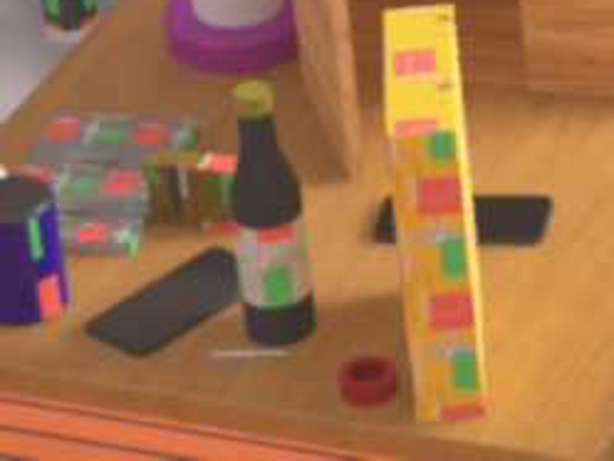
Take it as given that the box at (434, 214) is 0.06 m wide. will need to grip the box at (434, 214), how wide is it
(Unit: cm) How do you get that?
Actual size ≈ 6.0 cm (your figure)
So the width is 6.0 cm.
